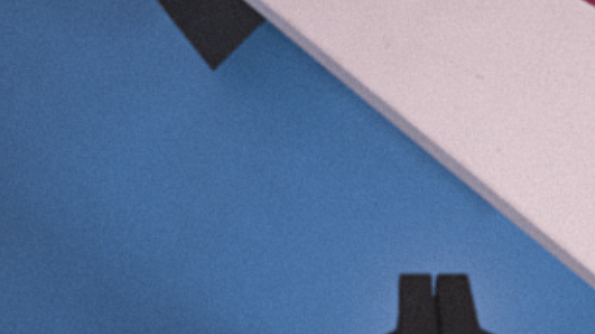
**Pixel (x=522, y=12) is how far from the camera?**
approximately 8.9 inches

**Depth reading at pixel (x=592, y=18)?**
approximately 8.5 inches

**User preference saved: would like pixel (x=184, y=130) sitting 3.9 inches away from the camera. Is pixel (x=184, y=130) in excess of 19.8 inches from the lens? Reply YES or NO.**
YES

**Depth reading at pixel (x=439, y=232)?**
approximately 37 inches

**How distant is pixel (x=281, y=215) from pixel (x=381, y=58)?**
approximately 31.4 inches

